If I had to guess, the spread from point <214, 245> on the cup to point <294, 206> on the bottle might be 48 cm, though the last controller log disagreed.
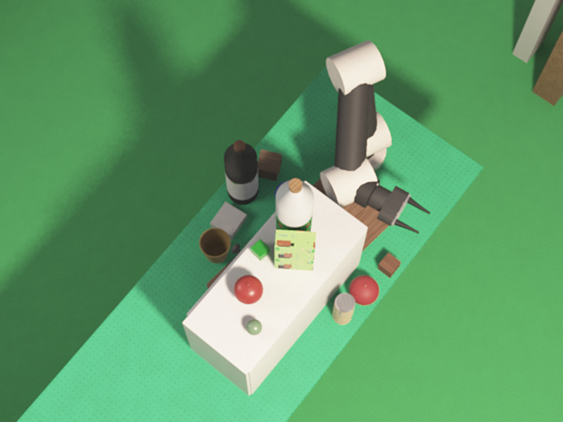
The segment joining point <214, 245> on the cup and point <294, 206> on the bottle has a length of 58 cm.
